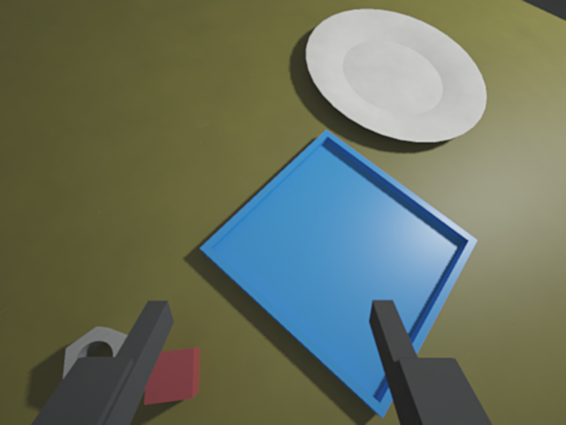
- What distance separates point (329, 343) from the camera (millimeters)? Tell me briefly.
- The distance between the lens and point (329, 343) is 240 mm.
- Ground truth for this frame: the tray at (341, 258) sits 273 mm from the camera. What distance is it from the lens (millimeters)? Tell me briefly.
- The tray at (341, 258) has a depth from the camera of 273 mm.
